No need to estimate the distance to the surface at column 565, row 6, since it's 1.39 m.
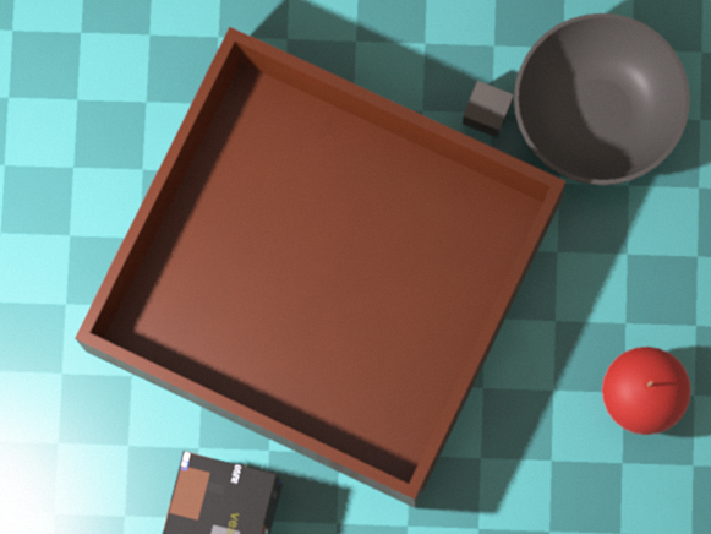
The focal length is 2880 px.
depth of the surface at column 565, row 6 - 1.39 m.
